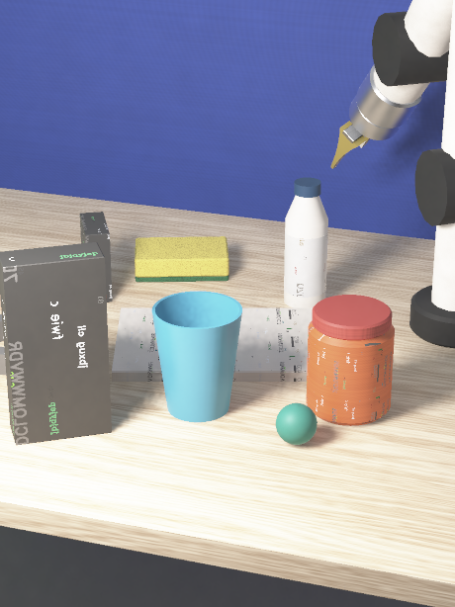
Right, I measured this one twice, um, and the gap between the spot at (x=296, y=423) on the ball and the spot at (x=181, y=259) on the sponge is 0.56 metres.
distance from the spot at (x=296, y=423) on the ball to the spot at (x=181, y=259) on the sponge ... 0.56 metres.
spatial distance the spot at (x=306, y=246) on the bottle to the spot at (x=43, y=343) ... 0.54 metres.
